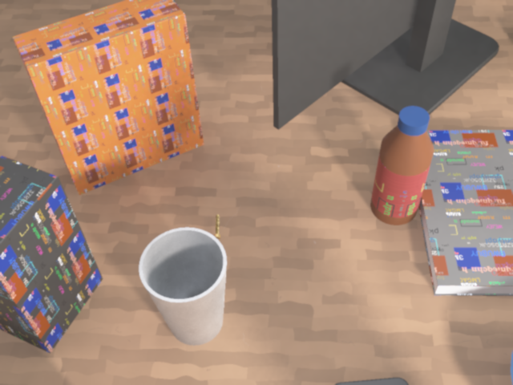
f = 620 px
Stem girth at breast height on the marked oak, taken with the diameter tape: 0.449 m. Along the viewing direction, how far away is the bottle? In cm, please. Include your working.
Physical span: about 5.3 cm
Edges: (378, 159), (427, 171)
Span in the image = sqrt((427 - 378)^2 + (171 - 159)^2) = 50 px
Depth = focal length * physical span / span in the image = 620 * 5.3 / 50 = 65.7 cm
